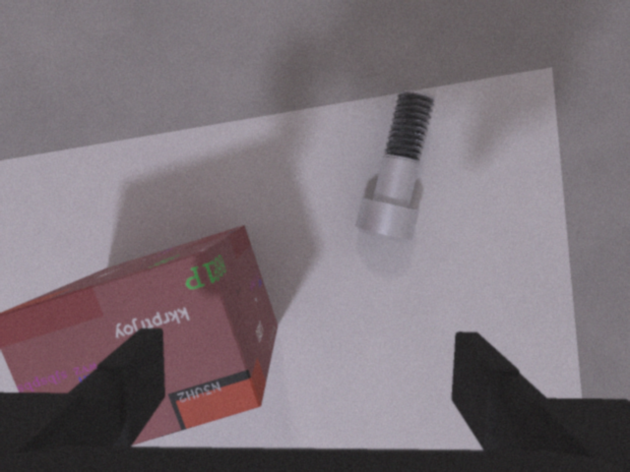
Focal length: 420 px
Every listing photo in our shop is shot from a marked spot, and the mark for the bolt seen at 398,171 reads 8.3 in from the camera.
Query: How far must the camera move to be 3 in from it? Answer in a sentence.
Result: That would be 5.3 in.
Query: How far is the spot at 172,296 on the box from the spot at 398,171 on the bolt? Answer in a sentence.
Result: The 3D distance between the spot at 172,296 on the box and the spot at 398,171 on the bolt comes to 4.9 in.
